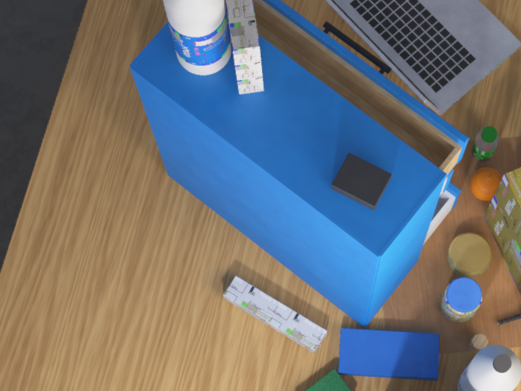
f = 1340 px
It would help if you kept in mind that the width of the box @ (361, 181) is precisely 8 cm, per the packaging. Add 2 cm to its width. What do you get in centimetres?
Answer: 10
